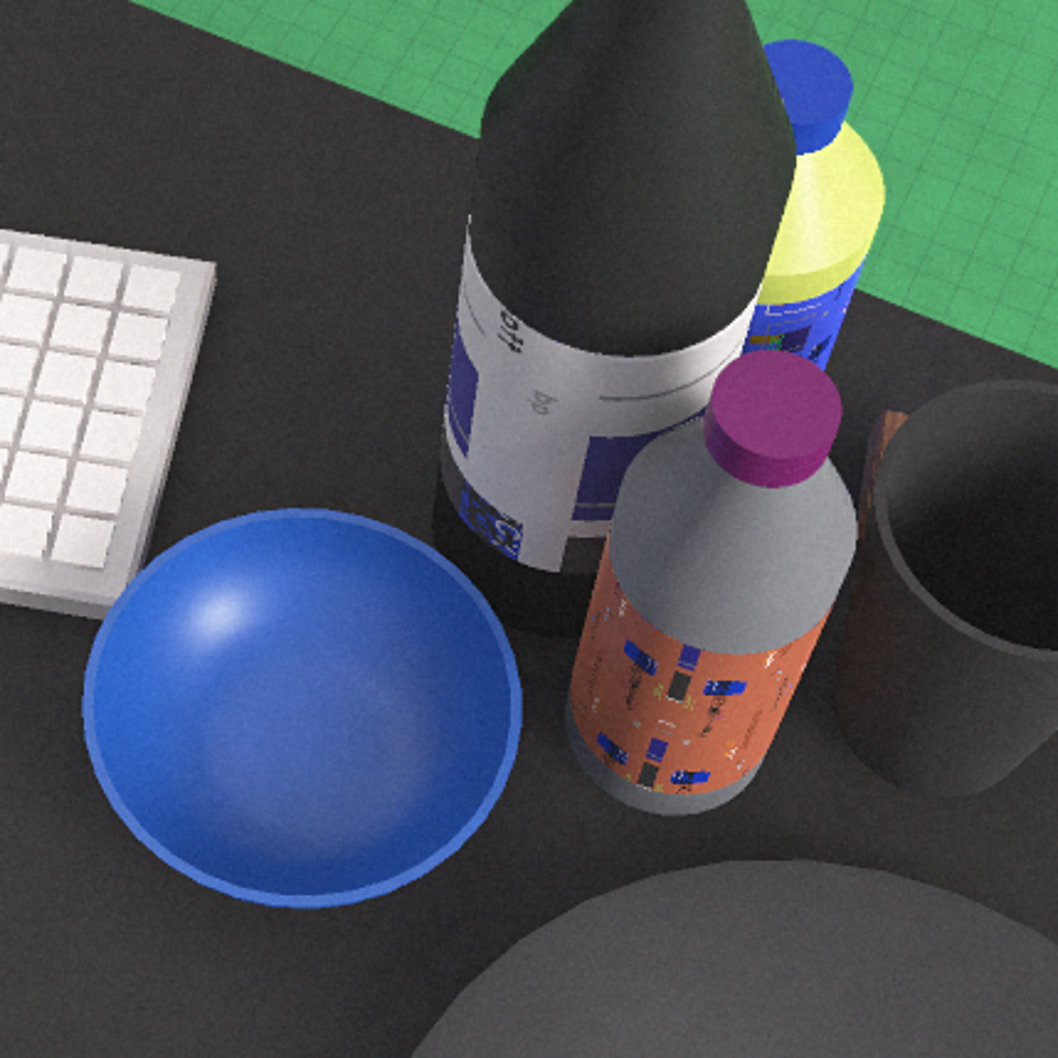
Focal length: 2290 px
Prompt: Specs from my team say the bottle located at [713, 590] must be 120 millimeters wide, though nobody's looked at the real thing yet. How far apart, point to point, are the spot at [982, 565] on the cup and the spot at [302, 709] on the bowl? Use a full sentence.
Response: The Euclidean distance from the spot at [982, 565] on the cup to the spot at [302, 709] on the bowl measures 201 millimeters.

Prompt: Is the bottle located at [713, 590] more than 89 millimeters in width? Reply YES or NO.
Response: NO

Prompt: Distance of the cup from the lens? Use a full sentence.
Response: The z-distance from the camera to the cup is 662 millimeters.

